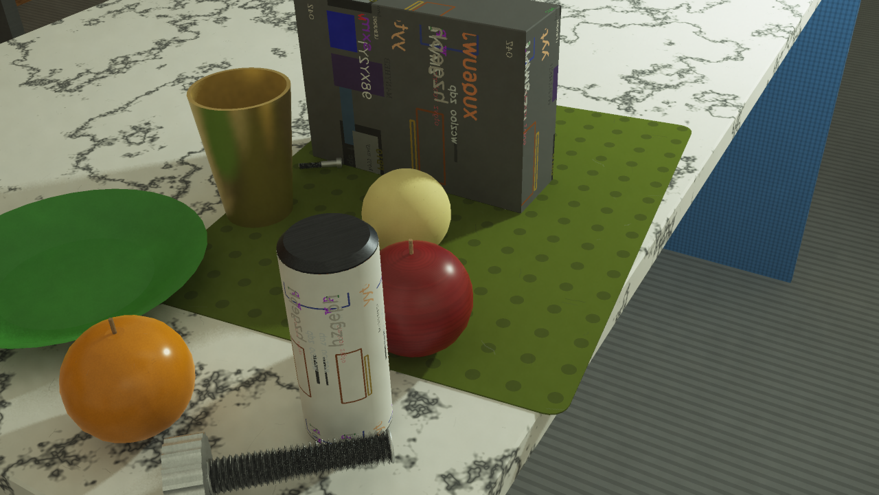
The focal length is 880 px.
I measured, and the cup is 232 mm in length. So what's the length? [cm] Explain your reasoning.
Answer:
True span ≈ 23.2 cm, as given
Answer: 23.2 cm
